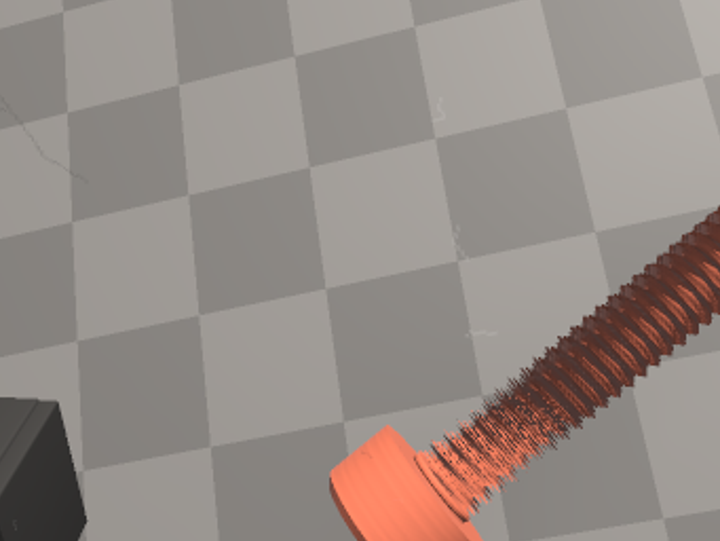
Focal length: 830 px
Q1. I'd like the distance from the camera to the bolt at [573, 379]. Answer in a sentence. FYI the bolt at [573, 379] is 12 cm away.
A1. The distance from the camera to the bolt at [573, 379] is 12 cm.

